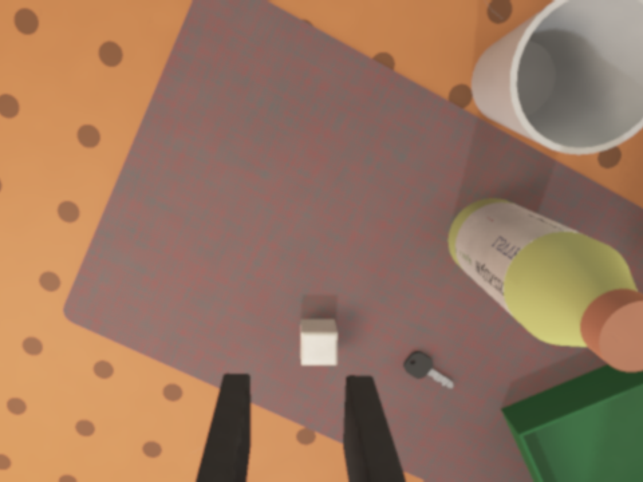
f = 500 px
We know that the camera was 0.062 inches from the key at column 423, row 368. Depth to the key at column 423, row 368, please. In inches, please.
0.062 inches can't be right. It looks like about 14.4 inches.
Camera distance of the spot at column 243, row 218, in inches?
13 inches
